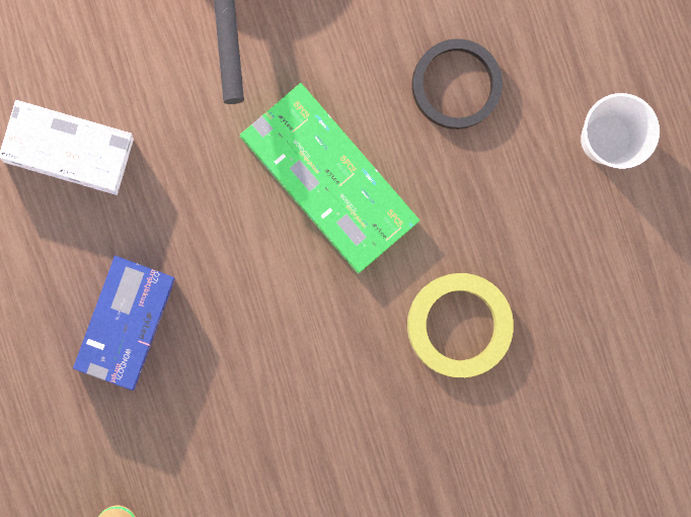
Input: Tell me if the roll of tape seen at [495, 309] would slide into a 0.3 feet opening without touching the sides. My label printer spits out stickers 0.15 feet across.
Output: No.
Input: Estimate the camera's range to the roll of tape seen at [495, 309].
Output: Roughly 8.9 feet.
